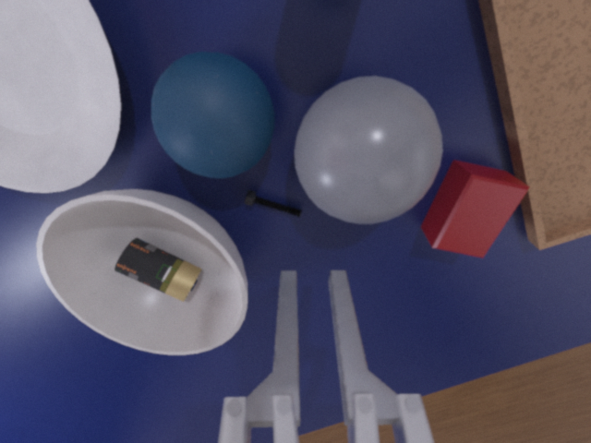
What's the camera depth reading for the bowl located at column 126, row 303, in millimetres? Close to 216 mm.
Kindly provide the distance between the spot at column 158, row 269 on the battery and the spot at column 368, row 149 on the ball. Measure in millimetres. I'd say 158 mm.
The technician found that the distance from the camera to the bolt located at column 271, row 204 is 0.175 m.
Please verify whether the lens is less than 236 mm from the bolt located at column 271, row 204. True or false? true
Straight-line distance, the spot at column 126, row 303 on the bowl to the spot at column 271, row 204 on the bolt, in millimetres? Straight line: 126 mm.
